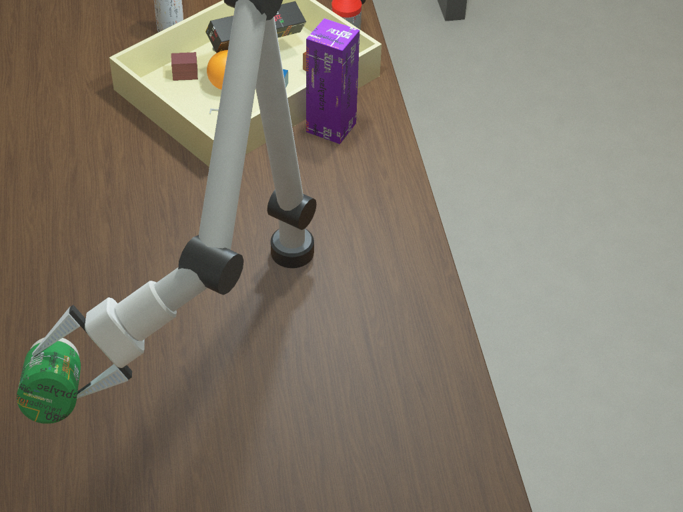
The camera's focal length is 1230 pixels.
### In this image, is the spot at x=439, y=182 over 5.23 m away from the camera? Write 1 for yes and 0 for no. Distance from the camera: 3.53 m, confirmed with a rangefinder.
0

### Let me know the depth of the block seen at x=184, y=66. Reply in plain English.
The depth of the block seen at x=184, y=66 is 2.43 m.

